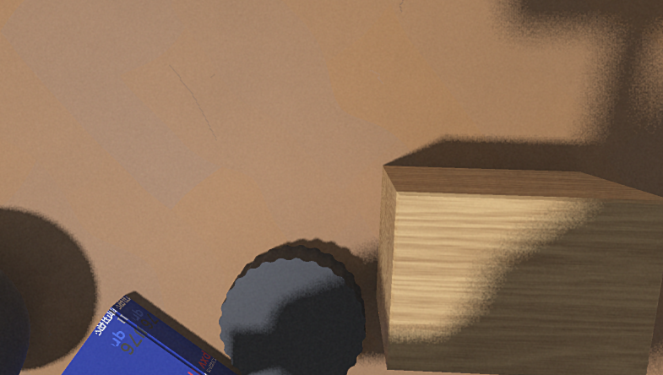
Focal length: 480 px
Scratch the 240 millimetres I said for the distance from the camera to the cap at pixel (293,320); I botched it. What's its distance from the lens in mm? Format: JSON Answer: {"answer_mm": 173}
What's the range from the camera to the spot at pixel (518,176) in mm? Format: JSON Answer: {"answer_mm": 158}
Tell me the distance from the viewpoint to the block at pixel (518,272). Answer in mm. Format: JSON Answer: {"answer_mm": 128}
